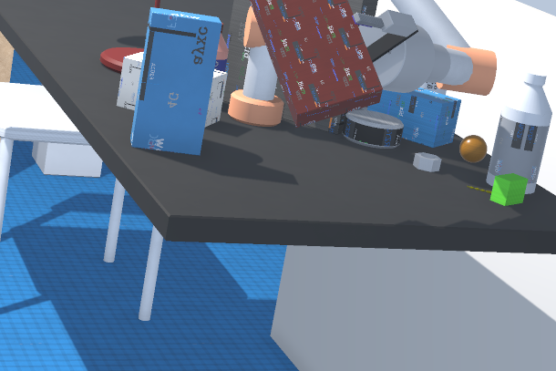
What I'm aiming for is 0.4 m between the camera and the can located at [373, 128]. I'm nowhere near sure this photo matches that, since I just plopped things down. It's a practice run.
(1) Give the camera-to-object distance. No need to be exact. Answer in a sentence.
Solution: The depth is 1.9 m.
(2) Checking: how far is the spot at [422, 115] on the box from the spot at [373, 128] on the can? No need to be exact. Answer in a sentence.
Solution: I get 0.1 m.
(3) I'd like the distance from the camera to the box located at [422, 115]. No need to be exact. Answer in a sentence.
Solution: I'd estimate 2 m.
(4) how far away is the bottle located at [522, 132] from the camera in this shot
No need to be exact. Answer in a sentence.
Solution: Its depth is about 1.8 m.
